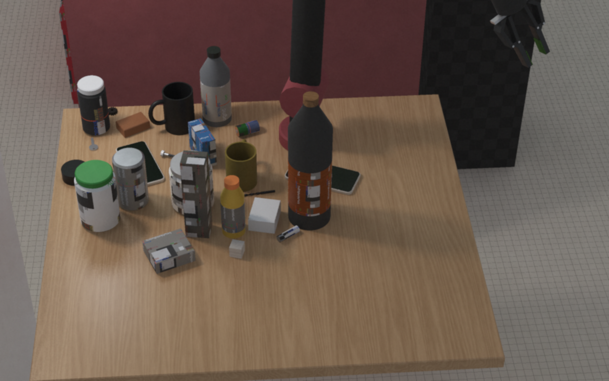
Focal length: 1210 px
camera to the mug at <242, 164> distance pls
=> Somewhere near 252 cm.
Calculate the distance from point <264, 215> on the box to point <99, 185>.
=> I'd say 34 cm.
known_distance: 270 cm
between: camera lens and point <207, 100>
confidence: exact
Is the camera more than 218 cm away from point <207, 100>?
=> yes
